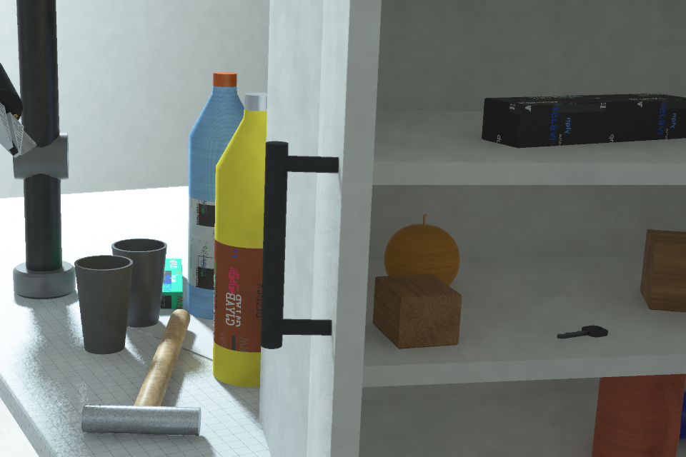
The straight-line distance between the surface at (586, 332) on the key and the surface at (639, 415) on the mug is 12.8 cm.
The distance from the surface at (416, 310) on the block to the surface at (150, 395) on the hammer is 36.2 cm.
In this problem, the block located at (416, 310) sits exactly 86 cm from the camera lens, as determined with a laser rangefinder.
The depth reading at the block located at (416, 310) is 86 cm.
